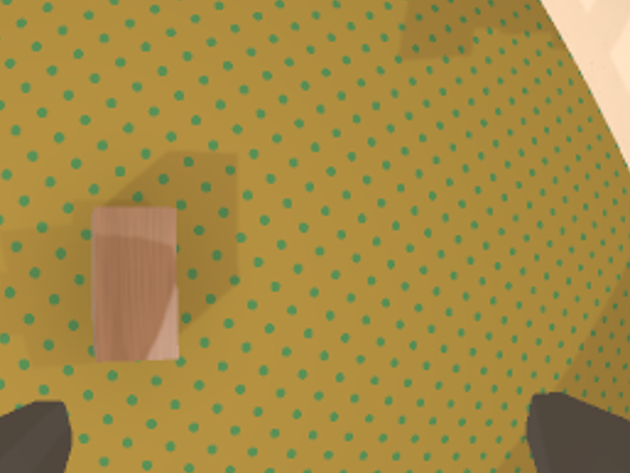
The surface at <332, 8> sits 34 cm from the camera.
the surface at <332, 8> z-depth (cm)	34
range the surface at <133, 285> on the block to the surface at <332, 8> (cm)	19.7
